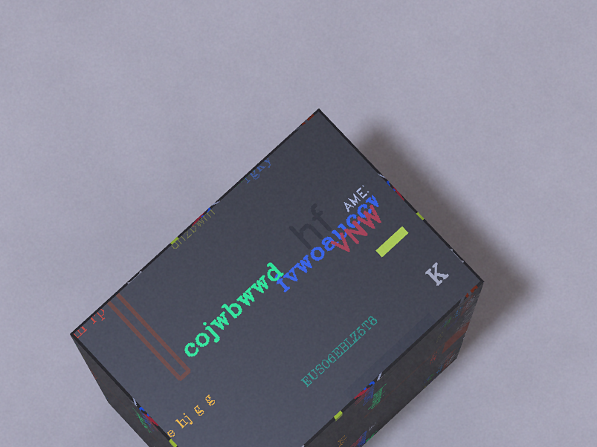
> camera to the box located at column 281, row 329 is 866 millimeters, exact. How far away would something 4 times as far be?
That would be 3464 millimeters.
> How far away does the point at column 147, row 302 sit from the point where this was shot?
868 millimeters.
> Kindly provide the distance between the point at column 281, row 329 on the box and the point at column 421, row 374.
I get 116 millimeters.
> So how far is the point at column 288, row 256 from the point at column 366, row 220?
I get 26 millimeters.
